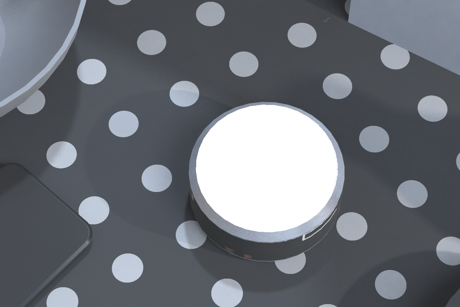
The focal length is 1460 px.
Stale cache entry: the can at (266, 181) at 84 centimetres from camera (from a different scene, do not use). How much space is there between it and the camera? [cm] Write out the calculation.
Real size ≈ 8.4 cm
Endpoints: (189, 179), (343, 183)
Apparent size = sqrt((343 - 189)^2 + (183 - 179)^2) = 154 px
Depth = focal length * real size / apparent size = 1460 * 8.4 / 154 = 79.6 cm
